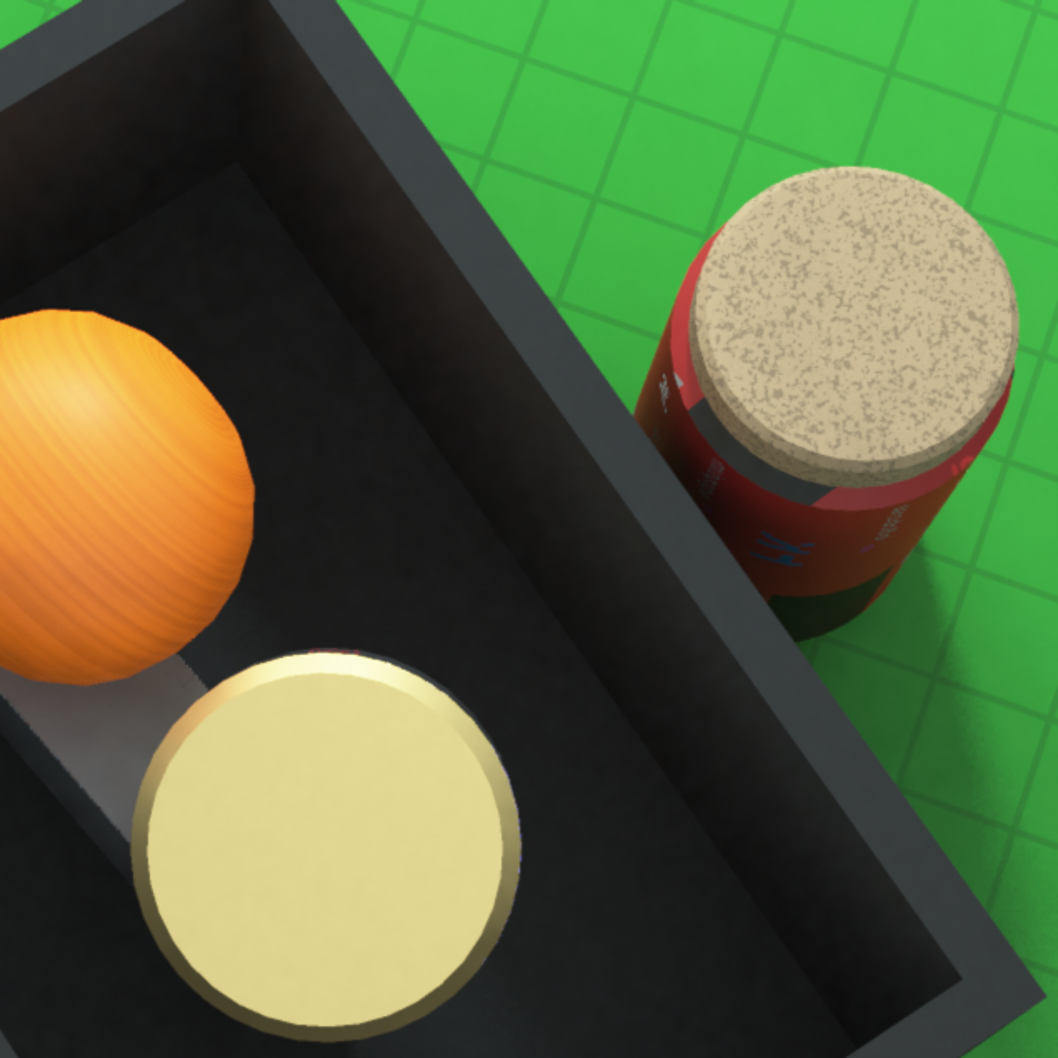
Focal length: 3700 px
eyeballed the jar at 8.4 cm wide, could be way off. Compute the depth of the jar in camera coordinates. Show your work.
Actual size ≈ 7.4 cm
Opposite edges: (680, 287), (960, 480)
Apparent size = √((960 − 680)² + (480 − 287)²) = 340 px
Distance from the camera = focal length × actual size ÷ apparent size = 3700 × 7.4 ÷ 340 = 80.5 cm
